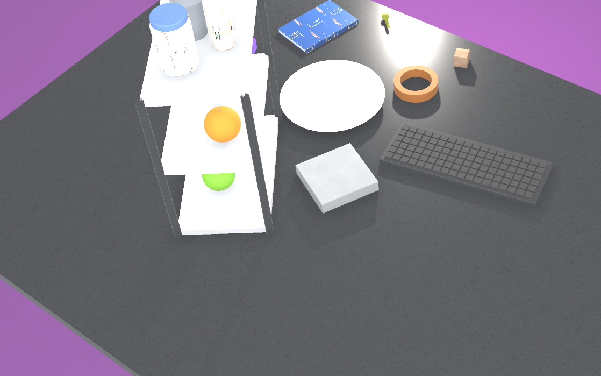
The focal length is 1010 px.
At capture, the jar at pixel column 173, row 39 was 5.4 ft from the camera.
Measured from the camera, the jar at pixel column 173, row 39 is 5.4 ft away.
